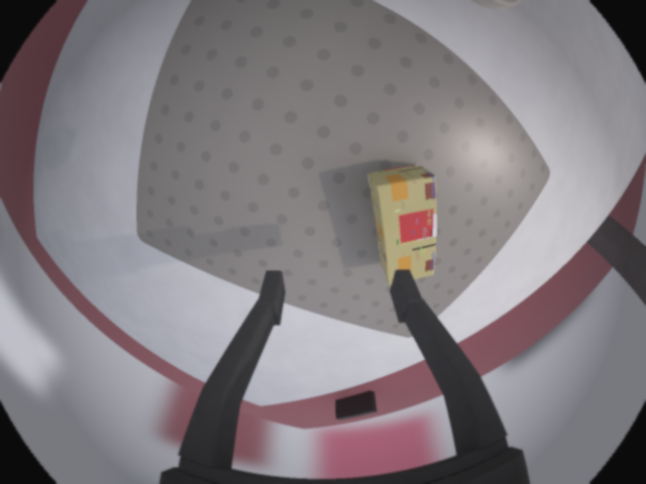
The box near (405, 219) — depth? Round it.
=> 0.15 m.
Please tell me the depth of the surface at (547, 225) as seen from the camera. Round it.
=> 0.19 m.
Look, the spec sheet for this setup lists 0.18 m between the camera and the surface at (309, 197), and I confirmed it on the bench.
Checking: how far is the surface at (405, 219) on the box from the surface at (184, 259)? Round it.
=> 0.23 m.
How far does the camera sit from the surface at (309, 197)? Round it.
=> 0.18 m.
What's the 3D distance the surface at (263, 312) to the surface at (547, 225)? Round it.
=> 0.35 m.
